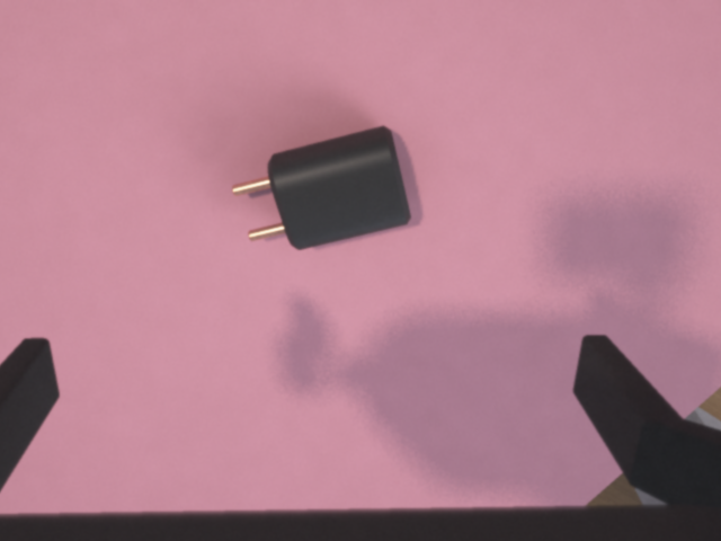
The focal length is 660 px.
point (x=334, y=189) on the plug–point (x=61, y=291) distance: 13 cm
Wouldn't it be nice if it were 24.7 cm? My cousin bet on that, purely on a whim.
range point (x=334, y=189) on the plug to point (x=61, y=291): 13 cm
